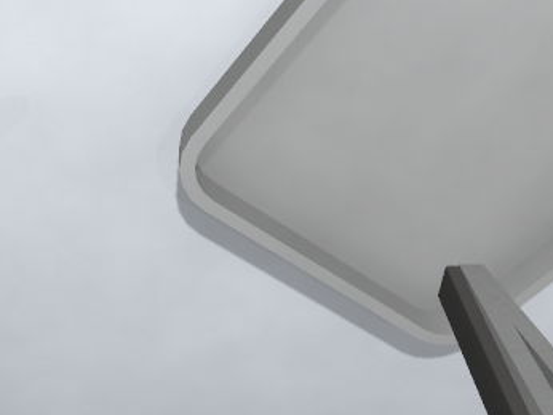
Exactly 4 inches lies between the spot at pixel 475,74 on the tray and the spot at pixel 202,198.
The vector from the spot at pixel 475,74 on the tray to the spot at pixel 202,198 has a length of 4 inches.
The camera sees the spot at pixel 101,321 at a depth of 12 inches.
